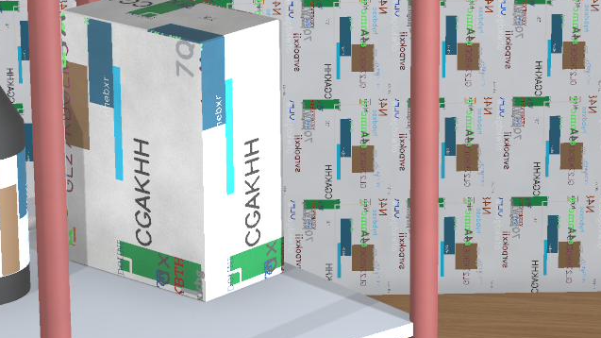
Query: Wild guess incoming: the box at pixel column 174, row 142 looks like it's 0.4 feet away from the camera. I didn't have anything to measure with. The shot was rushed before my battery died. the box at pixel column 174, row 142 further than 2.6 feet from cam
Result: Yes.
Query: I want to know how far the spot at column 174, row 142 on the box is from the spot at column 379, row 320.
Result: Around 0.5 feet.
